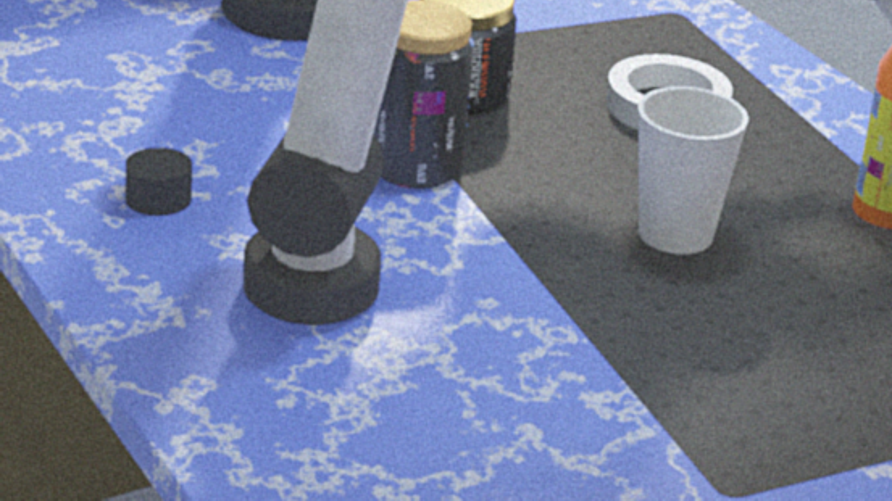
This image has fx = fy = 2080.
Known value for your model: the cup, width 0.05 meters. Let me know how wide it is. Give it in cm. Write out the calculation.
Physical span ≈ 5.0 cm (as stated)
So the width is 5.0 cm.
